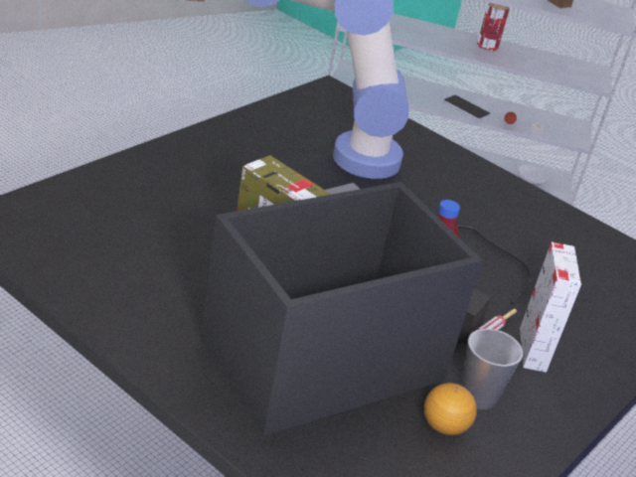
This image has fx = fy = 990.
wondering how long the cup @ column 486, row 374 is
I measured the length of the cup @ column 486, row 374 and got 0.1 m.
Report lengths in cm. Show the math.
True span = 10.0 cm (as stated)
There's nothing to calculate: the length is 10.0 cm.
